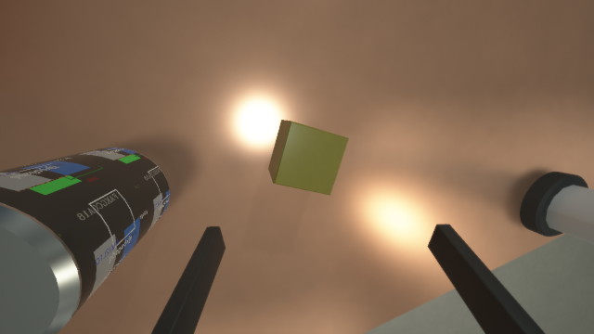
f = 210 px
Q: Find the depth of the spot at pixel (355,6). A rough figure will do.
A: The camera is separated from the spot at pixel (355,6) by 18 centimeters.
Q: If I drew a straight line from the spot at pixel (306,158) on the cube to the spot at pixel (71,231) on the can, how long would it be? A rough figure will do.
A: Taking depth into account, the spot at pixel (306,158) on the cube and the spot at pixel (71,231) on the can are 13 centimeters apart.
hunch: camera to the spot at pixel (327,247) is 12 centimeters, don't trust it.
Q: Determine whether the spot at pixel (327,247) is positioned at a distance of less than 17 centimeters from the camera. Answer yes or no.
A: No.
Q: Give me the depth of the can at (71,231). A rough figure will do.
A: The can at (71,231) is at a depth of 9 centimeters.
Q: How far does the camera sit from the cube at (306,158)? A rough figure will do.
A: Along the camera's viewing axis, the cube at (306,158) is 16 centimeters out.
